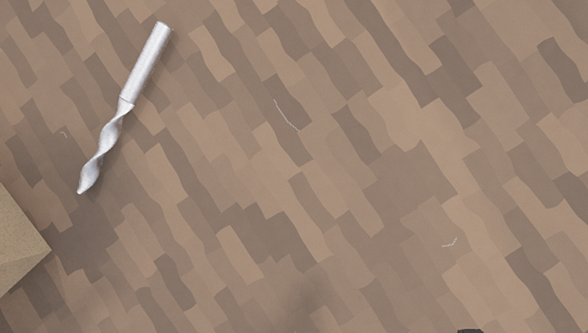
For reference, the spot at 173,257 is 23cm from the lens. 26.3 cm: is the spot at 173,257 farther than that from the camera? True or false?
False.
